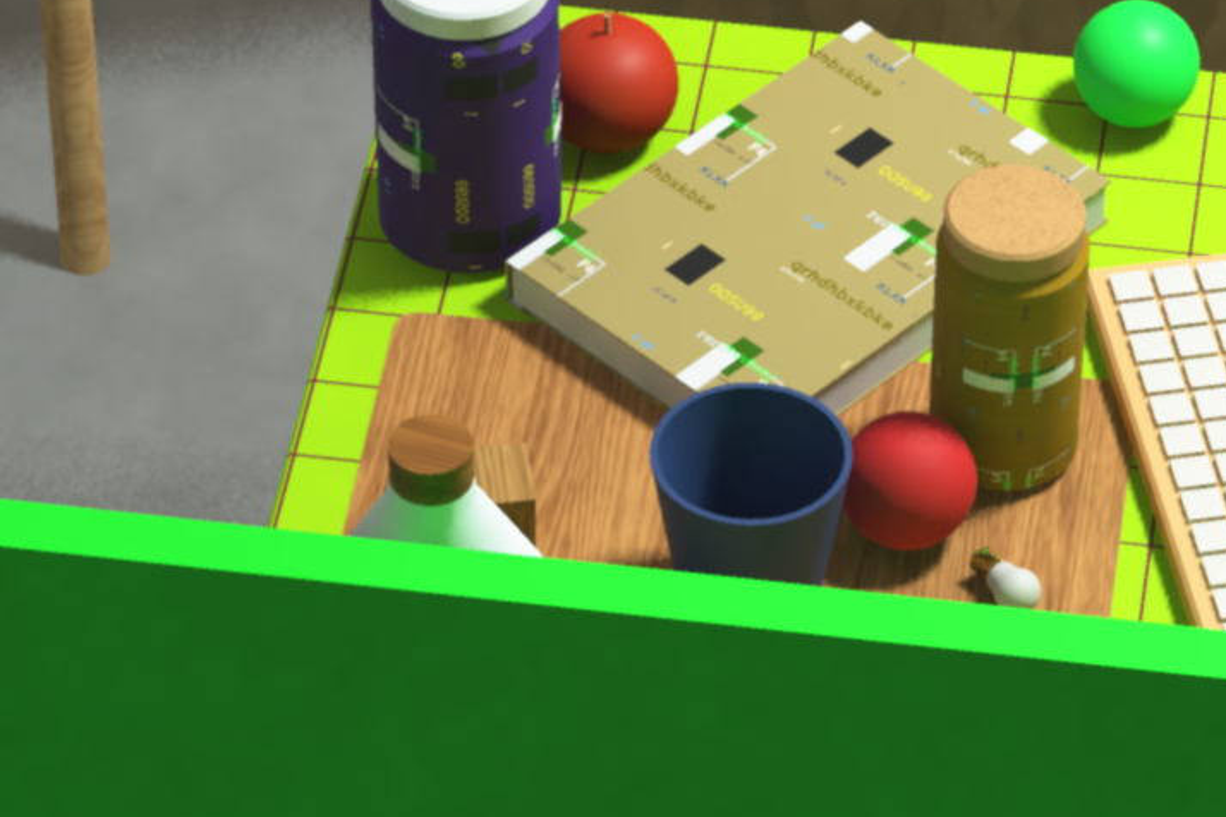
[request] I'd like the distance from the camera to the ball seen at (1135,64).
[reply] The z-distance from the camera to the ball seen at (1135,64) is 2.9 meters.
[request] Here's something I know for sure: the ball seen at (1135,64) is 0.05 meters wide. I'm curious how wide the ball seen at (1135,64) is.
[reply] The ball seen at (1135,64) has a width of 0.05 meters.
